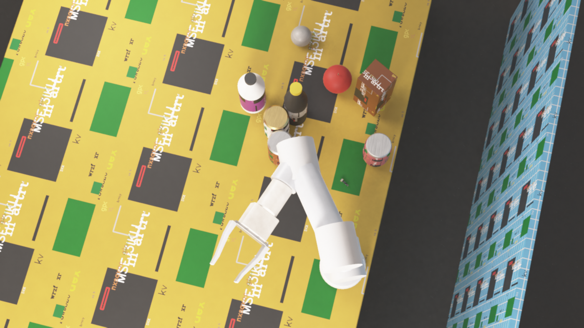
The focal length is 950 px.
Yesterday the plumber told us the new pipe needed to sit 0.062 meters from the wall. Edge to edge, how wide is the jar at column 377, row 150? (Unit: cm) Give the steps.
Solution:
Depth: about 242.2 cm
Opposite edges: (364, 145), (389, 154)
Size in the image = sqrt((389 - 364)^2 + (154 - 145)^2) = 27 px
Real size = depth * size in the image / focal length = 242.2 * 27 / 950 = 6.9 cm
